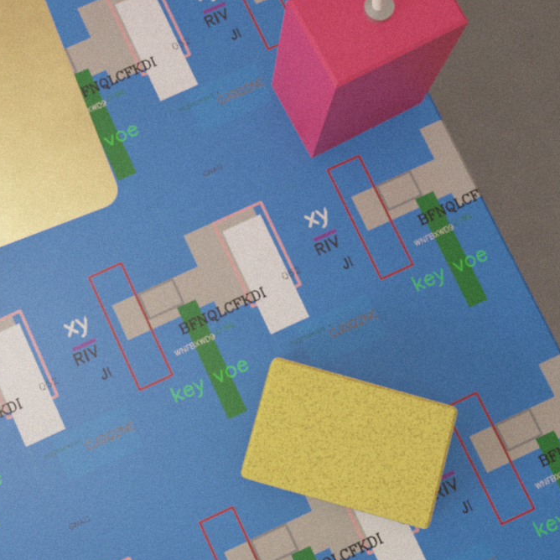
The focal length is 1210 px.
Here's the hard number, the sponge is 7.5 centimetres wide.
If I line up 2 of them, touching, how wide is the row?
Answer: 15 centimetres
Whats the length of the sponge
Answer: approx. 11.7 centimetres
